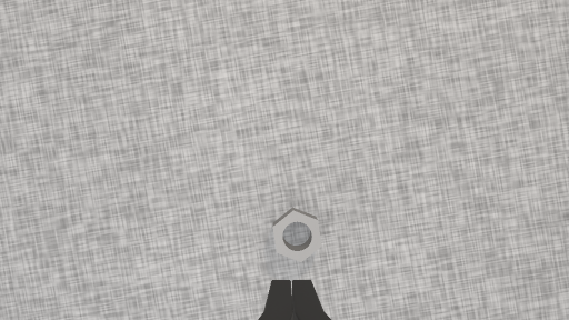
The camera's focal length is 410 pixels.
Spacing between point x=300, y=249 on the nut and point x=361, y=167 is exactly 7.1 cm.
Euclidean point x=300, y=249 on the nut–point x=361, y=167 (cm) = 7.1
